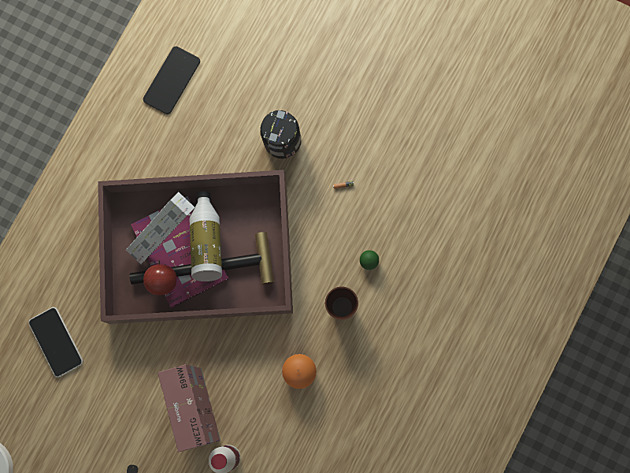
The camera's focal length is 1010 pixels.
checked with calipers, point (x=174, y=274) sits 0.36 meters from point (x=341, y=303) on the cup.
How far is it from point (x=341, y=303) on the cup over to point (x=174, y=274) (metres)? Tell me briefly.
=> 0.36 meters, going by the figure you gave.
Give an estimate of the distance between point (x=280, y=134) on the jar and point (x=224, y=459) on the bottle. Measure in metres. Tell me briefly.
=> I get 0.67 meters.
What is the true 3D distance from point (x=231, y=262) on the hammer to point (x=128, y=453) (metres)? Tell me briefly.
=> 0.46 meters
